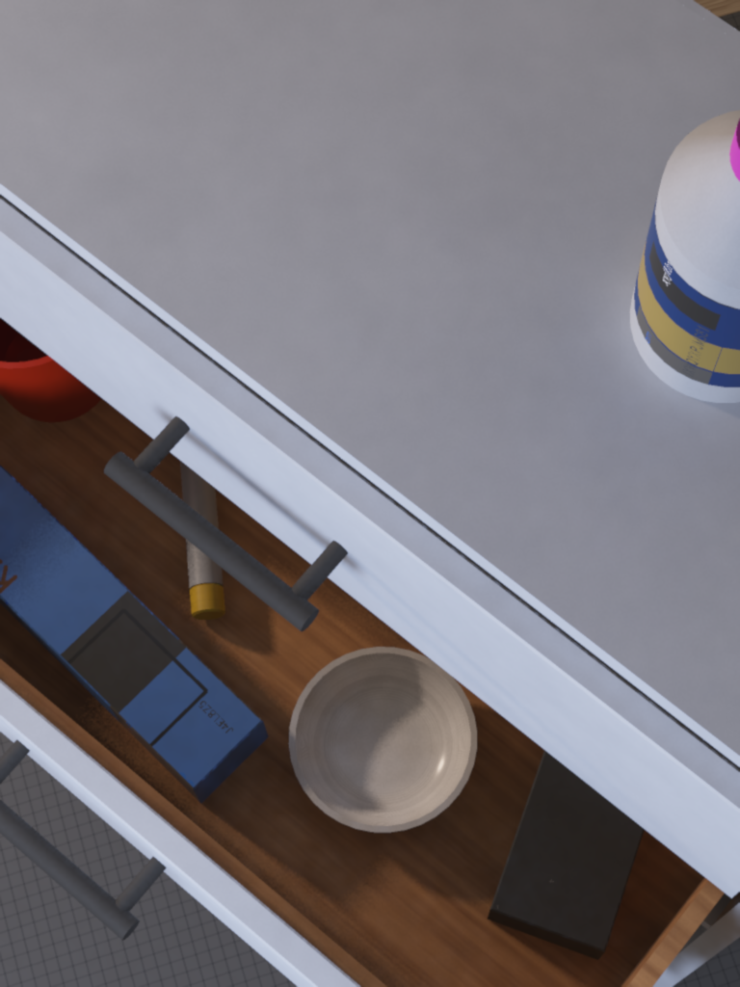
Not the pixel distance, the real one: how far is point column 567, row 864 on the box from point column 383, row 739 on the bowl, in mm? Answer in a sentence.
It comes to 109 mm.
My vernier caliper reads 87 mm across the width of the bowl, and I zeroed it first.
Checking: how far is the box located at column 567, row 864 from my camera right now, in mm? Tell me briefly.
885 mm.
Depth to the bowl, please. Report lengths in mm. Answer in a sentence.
It's 937 mm away.
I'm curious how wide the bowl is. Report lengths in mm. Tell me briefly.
87 mm wide.
